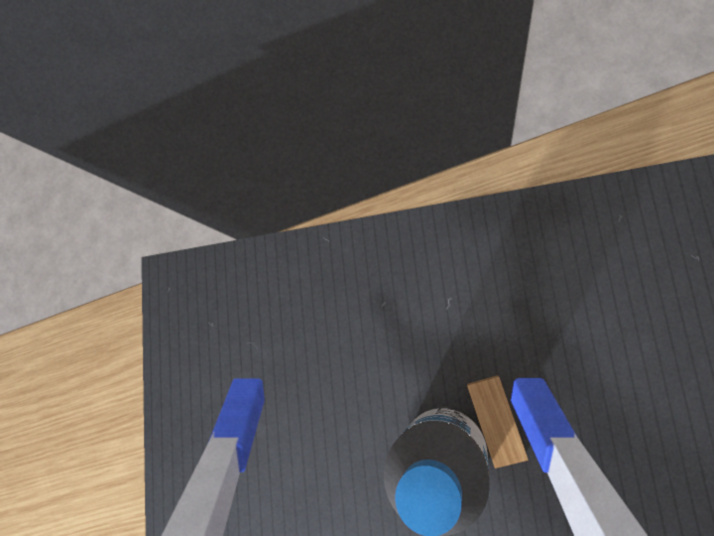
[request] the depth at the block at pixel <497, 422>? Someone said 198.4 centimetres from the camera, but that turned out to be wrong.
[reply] ~31 centimetres
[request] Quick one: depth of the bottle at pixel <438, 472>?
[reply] ~21.5 centimetres
